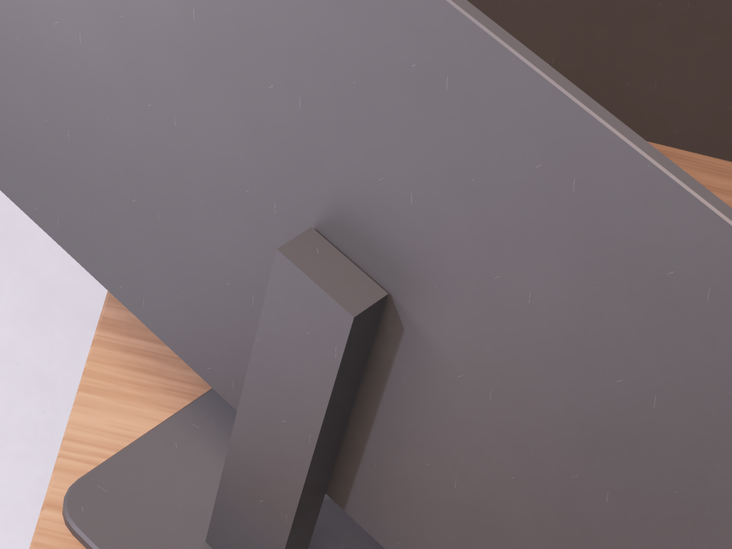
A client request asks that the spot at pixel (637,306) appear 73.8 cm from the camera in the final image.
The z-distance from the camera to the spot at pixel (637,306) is 88.8 cm.
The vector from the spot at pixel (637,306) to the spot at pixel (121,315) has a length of 52.1 cm.
